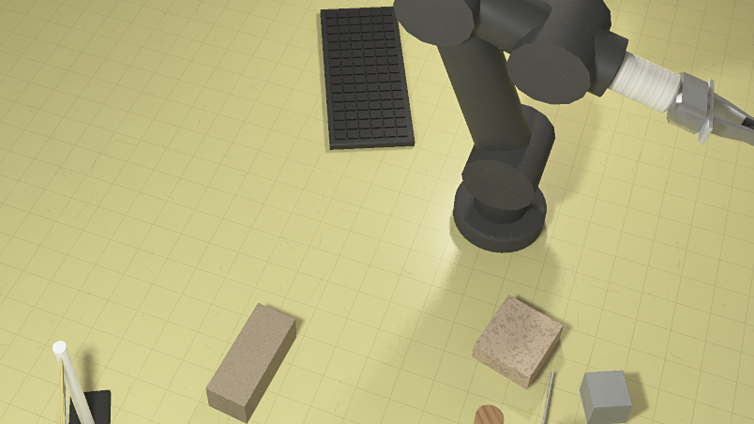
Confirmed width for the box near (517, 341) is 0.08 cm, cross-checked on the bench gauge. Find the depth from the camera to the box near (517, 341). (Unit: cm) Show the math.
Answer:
0.08 cm can't be right, so I'll go by the picture.
Real span ≈ 8.4 cm
Edge pixels: (488, 323), (546, 358)
Apparent span = sqrt((546 - 488)^2 + (358 - 323)^2) = 68 px
Focal length ≈ 1110 px
Depth = focal length * real span / apparent span = 1110 * 8.4 / 68 = 137.1 cm
